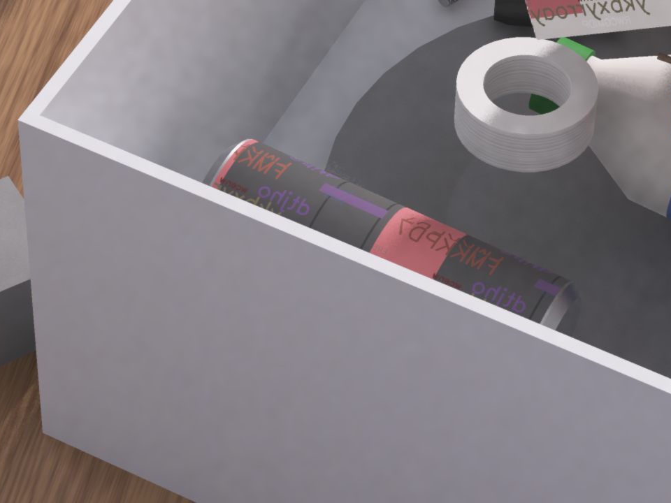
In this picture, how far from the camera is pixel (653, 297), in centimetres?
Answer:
approximately 104.8 cm
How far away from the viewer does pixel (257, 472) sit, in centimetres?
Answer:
approximately 95.6 cm
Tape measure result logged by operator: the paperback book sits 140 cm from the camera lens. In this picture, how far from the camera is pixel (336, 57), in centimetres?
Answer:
approximately 112.6 cm
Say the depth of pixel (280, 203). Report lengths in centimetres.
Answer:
approximately 95.4 cm
